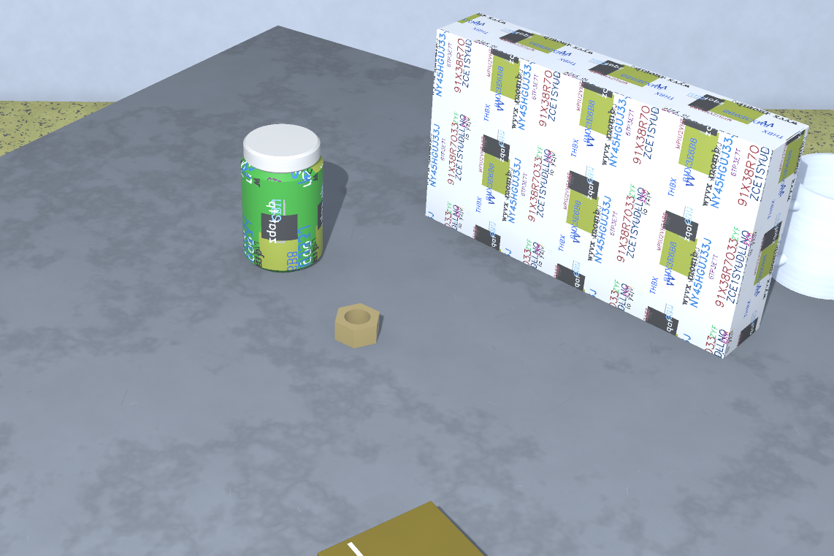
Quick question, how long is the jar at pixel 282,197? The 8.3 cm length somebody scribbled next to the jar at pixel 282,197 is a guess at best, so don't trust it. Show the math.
Depth ≈ 98.5 cm
Opposite edges: (281, 124), (281, 272)
Size in pixels = 272 − 124 = 148 px
Focal length ≈ 1200 px
True size = depth × size in pixels / focal length = 98.5 × 148 / 1200 = 12.1 cm
